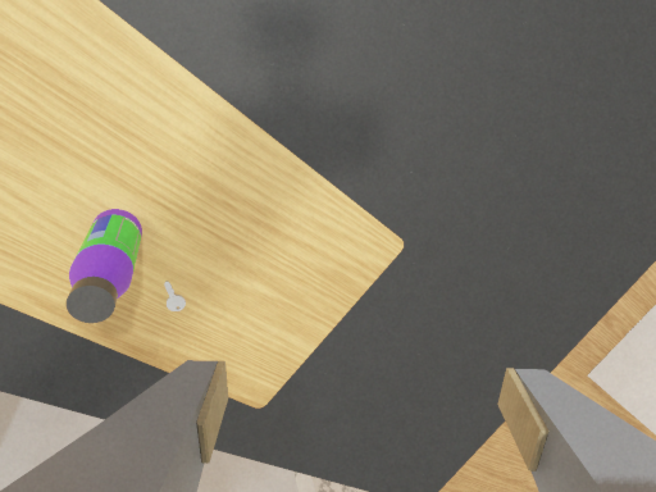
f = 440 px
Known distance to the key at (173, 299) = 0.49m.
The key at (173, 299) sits 0.49m from the camera.
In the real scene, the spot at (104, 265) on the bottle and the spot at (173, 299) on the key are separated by 0.153m, point to point.
